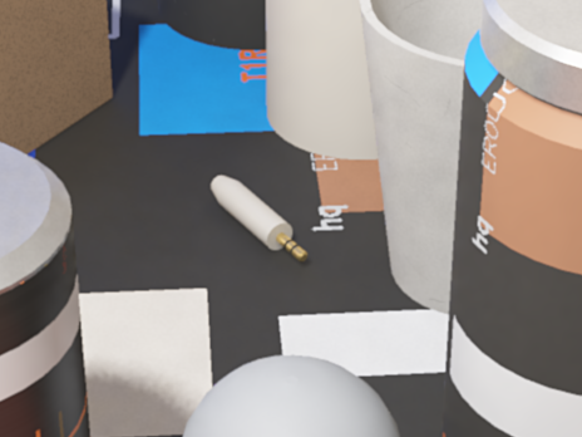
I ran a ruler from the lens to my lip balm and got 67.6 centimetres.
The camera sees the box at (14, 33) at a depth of 59.9 centimetres.
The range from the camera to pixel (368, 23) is 50.9 centimetres.
